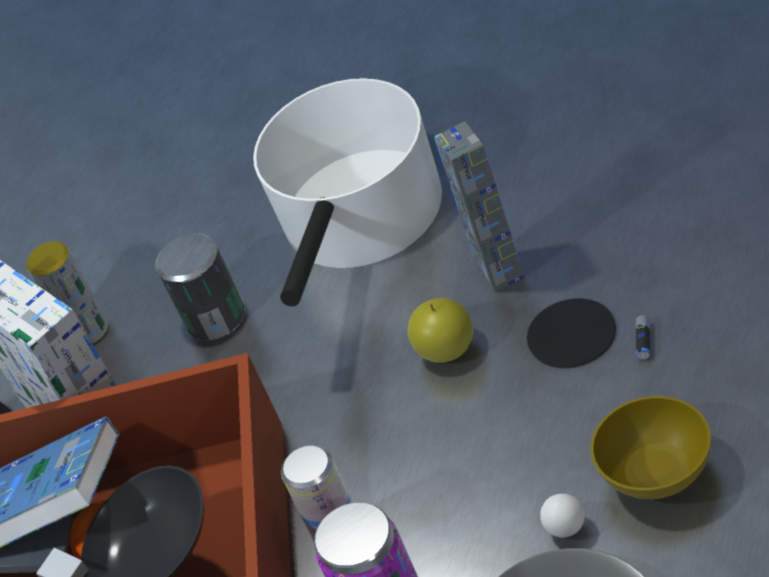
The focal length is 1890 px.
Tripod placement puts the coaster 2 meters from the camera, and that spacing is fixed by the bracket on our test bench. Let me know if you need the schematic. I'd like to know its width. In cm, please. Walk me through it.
Distance = 200.0 cm (your figure)
Edge pixels: (527, 344), (614, 322)
Size in pixels = √((614 − 527)² + (344 − 322)²) = 90 px
True size = distance × size in pixels / focal length = 200.0 × 90 / 1890 = 9.5 cm
